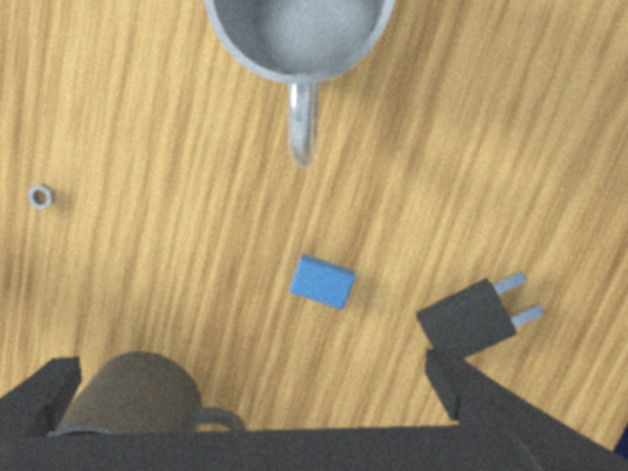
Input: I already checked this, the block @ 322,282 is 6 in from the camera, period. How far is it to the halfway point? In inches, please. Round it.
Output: It works out to 3 in.
